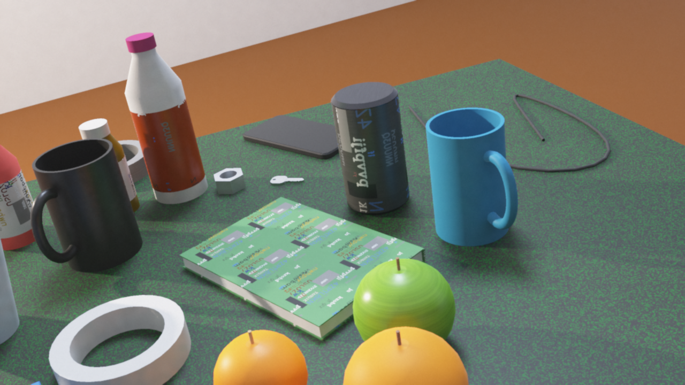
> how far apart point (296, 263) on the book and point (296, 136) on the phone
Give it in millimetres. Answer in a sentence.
I get 310 mm.
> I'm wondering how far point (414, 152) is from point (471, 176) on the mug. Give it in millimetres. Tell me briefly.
Just about 234 mm.
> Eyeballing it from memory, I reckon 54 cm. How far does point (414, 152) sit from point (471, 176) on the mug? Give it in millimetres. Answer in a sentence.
They're about 234 mm apart.
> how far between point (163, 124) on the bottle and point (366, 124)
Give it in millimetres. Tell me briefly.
~237 mm
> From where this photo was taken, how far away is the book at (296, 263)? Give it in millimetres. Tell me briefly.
About 669 mm.
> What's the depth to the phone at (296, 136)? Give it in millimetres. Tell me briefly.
Estimated at 947 mm.
